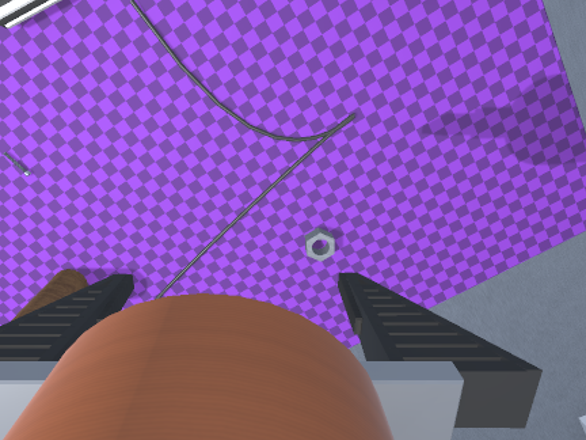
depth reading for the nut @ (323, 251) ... 36.3cm
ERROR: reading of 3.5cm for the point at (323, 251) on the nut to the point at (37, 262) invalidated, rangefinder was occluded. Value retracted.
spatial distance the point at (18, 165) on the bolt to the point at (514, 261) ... 47.5cm
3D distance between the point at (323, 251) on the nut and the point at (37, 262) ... 27.8cm
